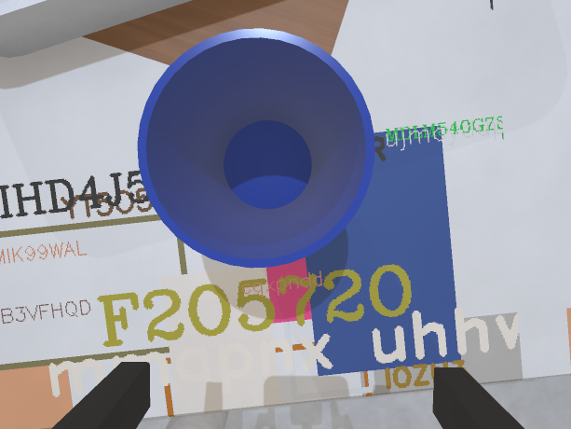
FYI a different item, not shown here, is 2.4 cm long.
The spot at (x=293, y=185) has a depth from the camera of 26.7 cm.
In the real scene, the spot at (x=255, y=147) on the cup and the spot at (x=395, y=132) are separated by 8.2 cm, point to point.
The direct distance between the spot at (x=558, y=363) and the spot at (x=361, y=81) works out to 20.4 cm.
